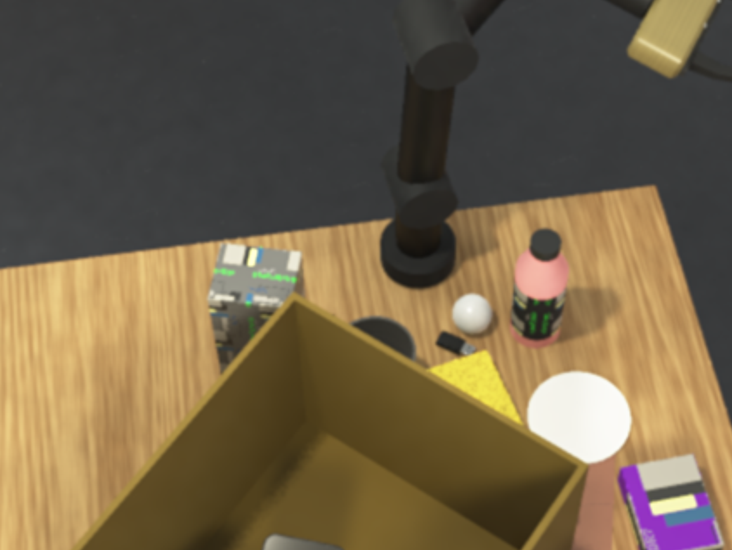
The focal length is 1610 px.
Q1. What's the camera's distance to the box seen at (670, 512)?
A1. 150 cm

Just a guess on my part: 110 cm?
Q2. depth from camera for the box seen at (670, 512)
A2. 150 cm

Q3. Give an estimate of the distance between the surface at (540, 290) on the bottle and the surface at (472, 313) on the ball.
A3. 9 cm

